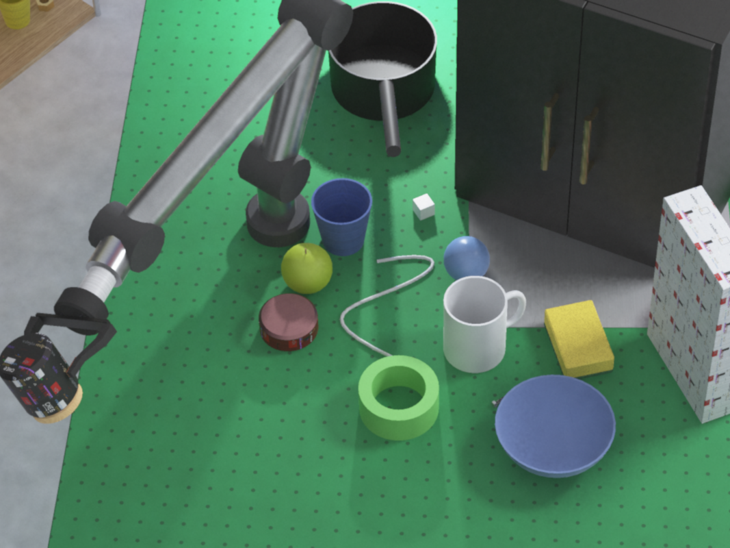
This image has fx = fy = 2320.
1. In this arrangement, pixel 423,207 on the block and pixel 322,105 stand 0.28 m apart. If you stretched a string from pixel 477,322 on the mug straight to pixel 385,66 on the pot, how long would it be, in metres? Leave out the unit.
0.53
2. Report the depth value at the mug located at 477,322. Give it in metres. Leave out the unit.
3.35
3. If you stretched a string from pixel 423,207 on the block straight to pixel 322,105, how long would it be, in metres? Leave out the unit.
0.28
